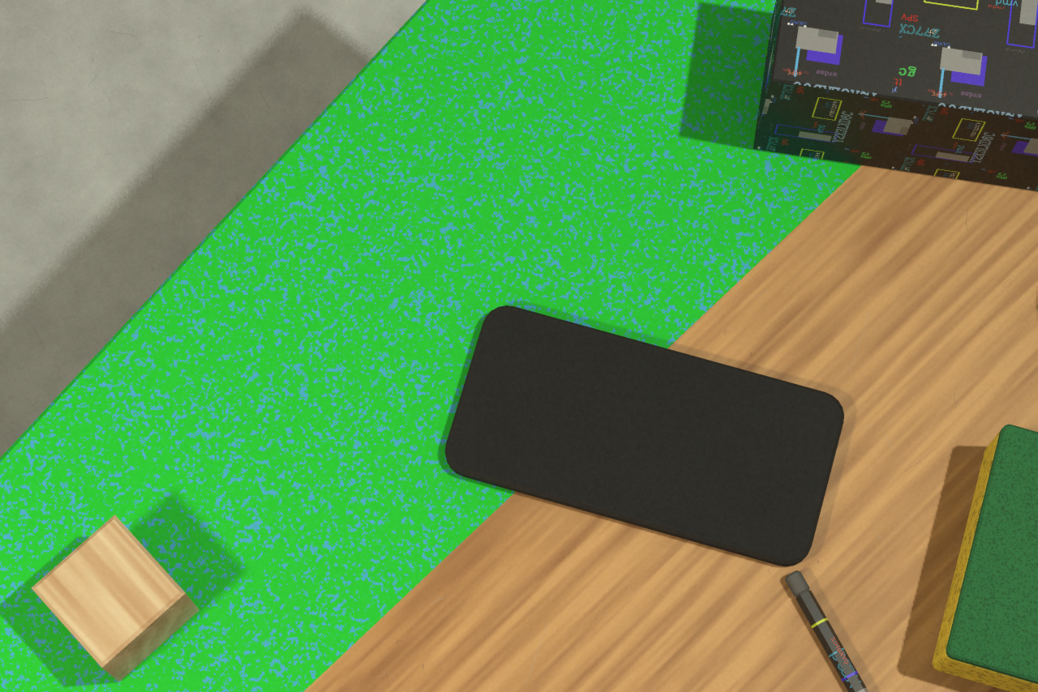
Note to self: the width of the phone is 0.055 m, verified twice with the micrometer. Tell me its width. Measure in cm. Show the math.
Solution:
Real size = 5.5 cm (from the question)
So the width is 5.5 cm.
